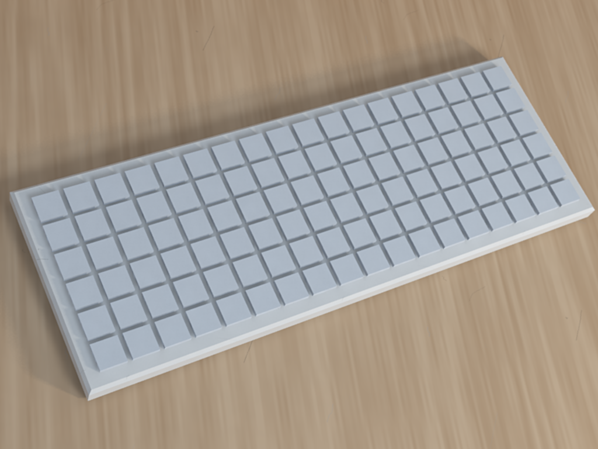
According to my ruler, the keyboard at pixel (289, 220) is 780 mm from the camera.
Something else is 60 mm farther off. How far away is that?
840 mm
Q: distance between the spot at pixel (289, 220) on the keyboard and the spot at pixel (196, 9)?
220 mm
